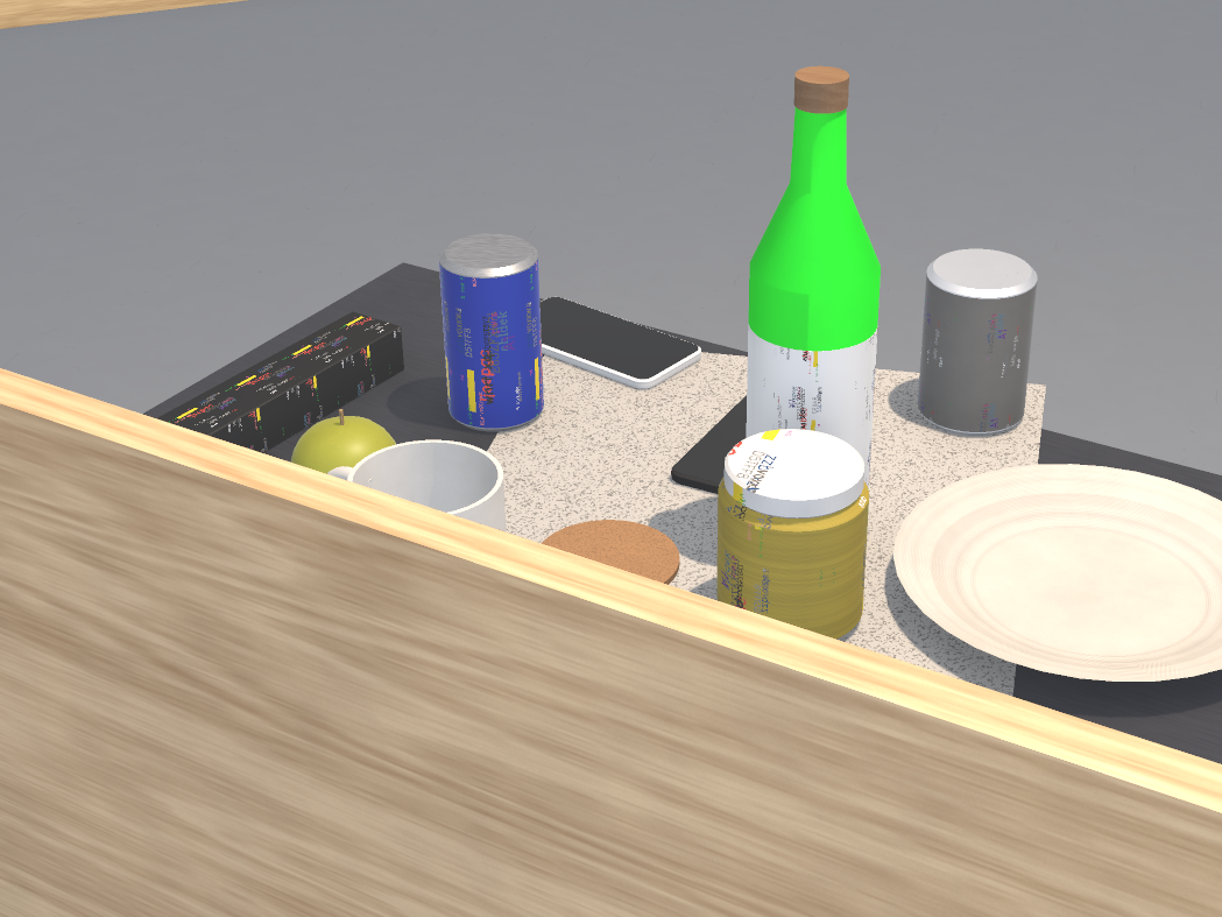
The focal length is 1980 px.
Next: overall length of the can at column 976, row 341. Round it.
13 cm
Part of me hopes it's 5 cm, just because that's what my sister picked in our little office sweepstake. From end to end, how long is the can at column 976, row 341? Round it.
13 cm
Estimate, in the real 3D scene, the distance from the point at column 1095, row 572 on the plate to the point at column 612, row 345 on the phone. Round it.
42 cm
